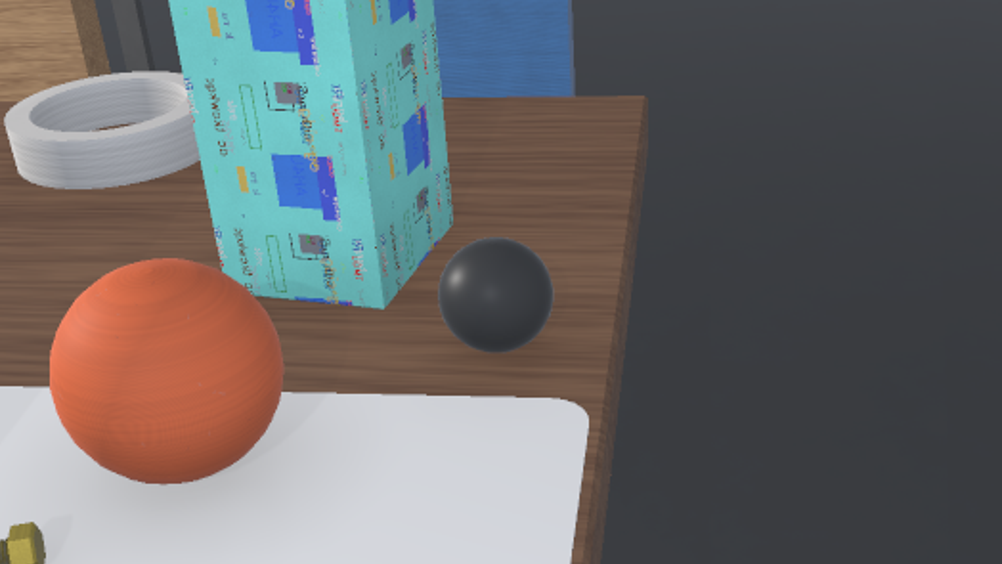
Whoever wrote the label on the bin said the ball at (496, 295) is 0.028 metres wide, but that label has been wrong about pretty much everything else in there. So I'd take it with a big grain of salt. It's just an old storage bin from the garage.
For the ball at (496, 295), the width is 0.038 metres.
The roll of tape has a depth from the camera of 0.575 metres.
